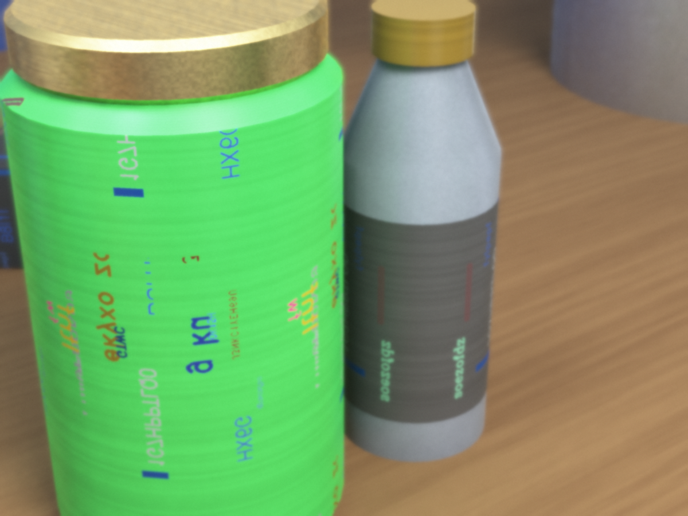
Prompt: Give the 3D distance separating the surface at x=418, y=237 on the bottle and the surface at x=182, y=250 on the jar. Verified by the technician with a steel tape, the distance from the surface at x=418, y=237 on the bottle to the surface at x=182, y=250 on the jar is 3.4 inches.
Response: 3.4 inches.

